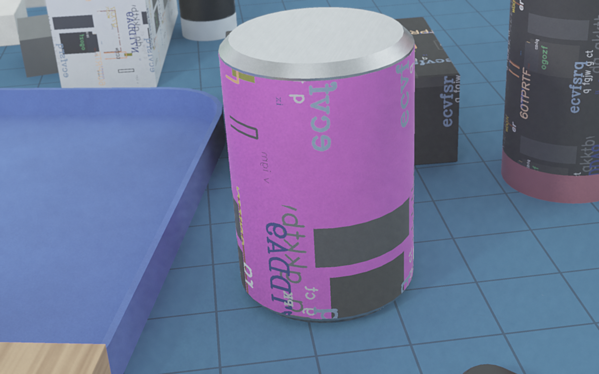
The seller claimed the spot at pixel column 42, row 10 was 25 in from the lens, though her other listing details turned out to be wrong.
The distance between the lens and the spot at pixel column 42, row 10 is 31.1 in.
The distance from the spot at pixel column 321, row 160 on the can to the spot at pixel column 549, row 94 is 5.7 in.
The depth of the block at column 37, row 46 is 24.9 in.
